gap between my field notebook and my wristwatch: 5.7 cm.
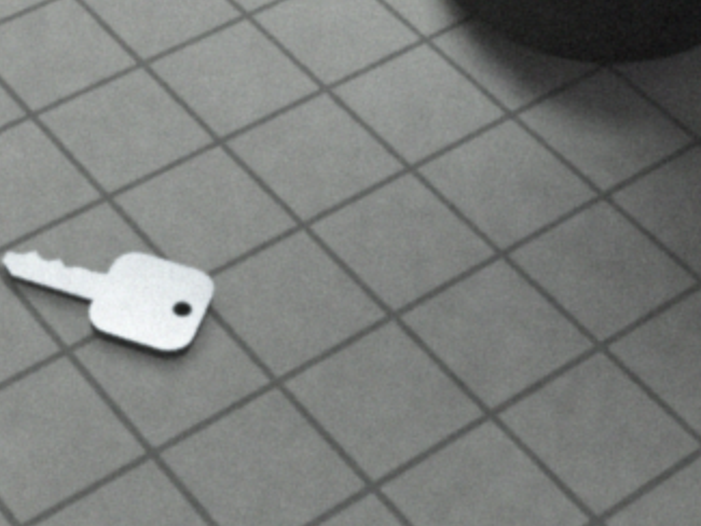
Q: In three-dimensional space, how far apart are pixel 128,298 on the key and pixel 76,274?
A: Around 1.1 cm.
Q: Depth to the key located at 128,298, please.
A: Around 34.6 cm.
